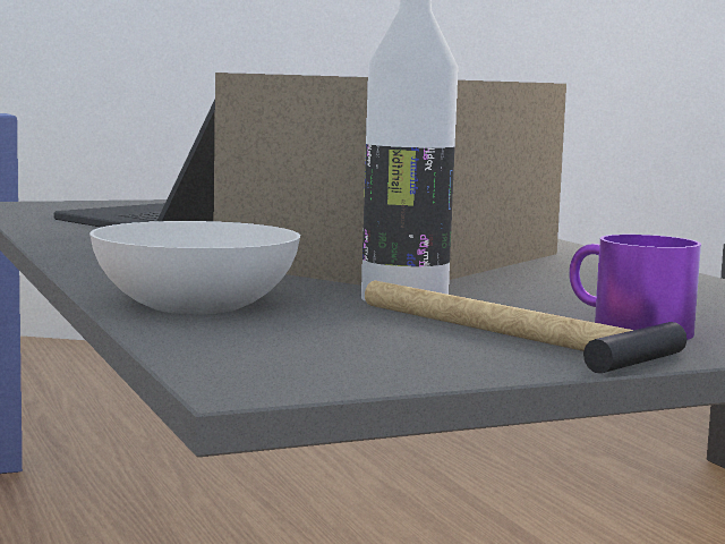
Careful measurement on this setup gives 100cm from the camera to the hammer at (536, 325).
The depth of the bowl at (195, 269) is 102.8cm.
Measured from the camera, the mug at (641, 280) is 102.3cm away.
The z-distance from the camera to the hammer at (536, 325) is 100cm.
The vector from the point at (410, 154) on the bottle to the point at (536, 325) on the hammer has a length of 22.4cm.
